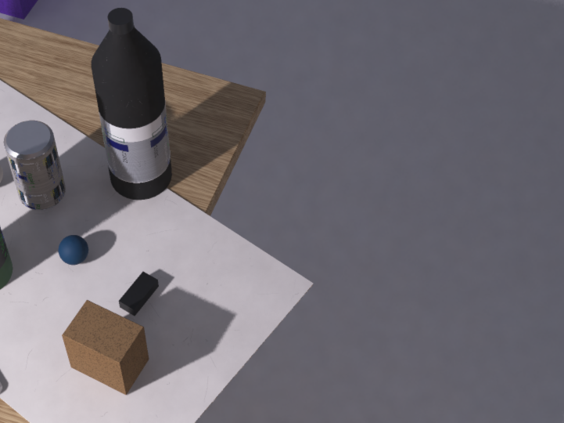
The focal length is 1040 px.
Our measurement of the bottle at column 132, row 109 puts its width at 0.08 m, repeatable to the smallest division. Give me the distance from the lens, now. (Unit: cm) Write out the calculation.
True size ≈ 8.0 cm (given)
Edges: (99, 109), (164, 98)
Size in pixels = √((164 - 99)² + (109 - 98)²) = 66 px
Distance = focal length × true size / size in pixels = 1040 × 8.0 / 66 = 126.1 cm
